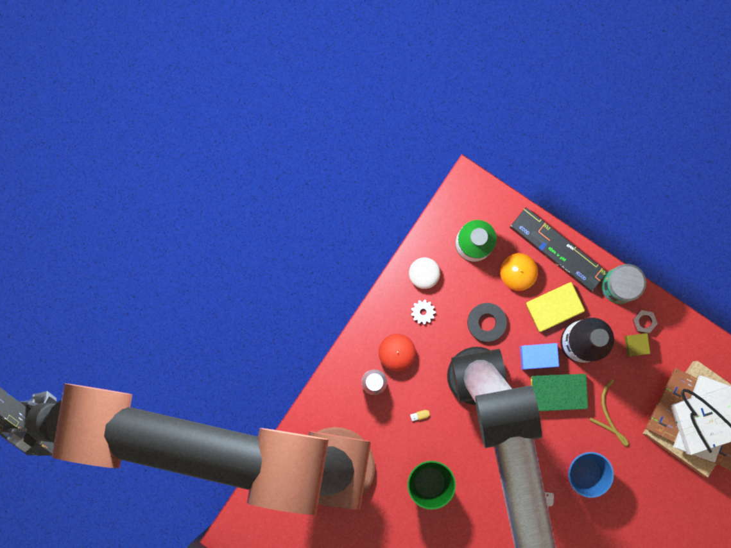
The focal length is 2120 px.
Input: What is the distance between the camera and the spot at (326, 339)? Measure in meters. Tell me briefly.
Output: Its depth is about 4.53 metres.
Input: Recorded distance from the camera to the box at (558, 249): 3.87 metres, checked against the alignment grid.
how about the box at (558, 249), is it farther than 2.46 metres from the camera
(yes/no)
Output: Yes
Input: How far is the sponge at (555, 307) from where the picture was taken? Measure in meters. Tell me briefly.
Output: 3.88 metres from the camera.
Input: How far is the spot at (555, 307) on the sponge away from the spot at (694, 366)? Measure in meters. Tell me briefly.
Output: Straight line: 0.27 metres.
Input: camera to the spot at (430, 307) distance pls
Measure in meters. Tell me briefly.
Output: 3.89 metres from the camera.
